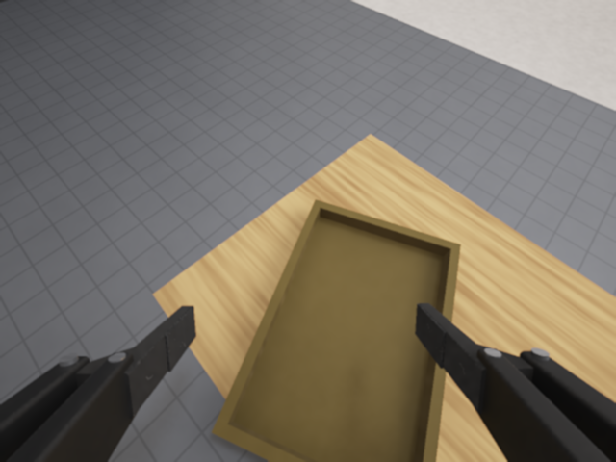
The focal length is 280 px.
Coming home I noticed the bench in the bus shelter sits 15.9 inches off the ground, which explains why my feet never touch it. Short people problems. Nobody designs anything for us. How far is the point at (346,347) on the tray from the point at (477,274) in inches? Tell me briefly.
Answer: Around 4.8 inches.
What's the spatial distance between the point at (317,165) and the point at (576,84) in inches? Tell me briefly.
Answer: roughly 102.9 inches
